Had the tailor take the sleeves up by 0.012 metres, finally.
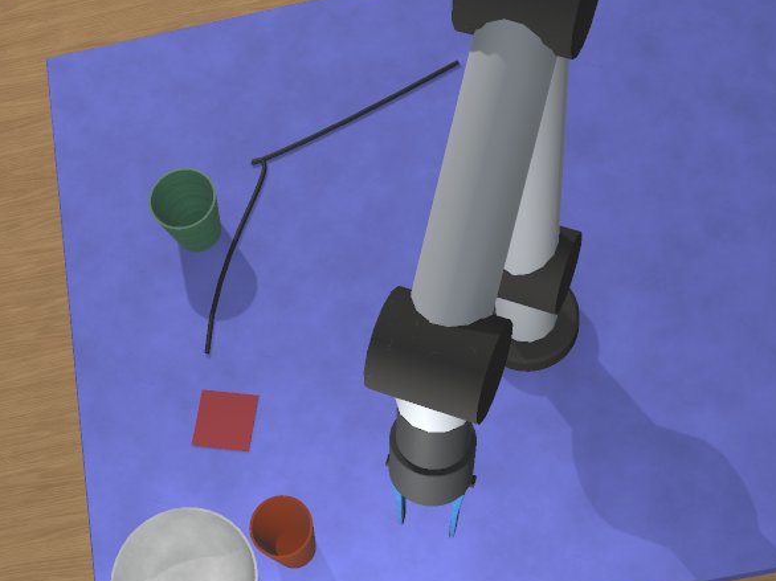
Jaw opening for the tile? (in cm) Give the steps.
Depth ≈ 179.5 cm
Edges: (197, 417), (253, 423)
Size in pixels = sqrt((253 - 197)^2 + (423 - 417)^2) = 56 px
Focal length ≈ 1490 px
True size = depth * size in pixels / focal length = 179.5 * 56 / 1490 = 6.7 cm
